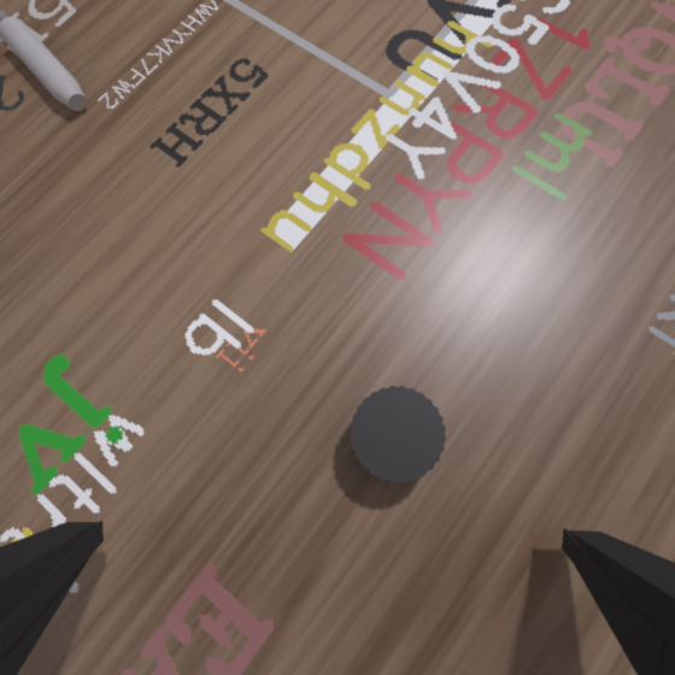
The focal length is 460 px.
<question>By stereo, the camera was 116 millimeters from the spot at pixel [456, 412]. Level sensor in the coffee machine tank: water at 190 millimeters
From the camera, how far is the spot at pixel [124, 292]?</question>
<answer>about 130 millimeters</answer>
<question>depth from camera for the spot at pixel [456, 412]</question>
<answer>116 millimeters</answer>
